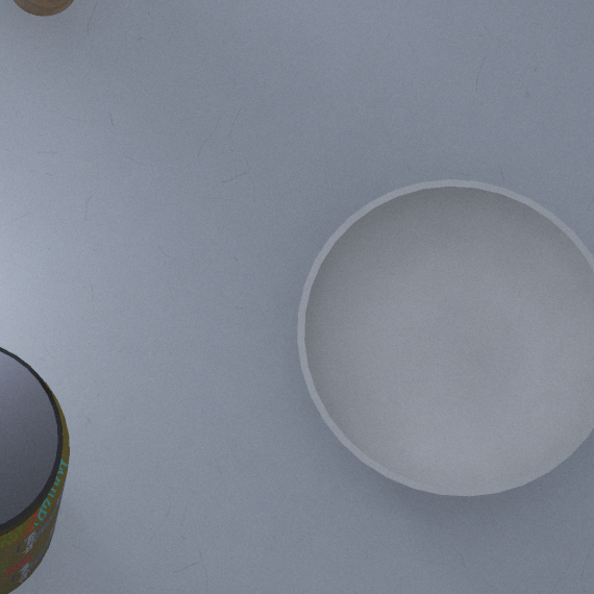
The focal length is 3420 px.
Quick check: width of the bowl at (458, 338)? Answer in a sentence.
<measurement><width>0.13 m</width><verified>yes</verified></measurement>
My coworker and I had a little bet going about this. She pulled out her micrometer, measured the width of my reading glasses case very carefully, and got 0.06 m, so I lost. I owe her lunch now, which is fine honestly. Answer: It's 0.13 m.
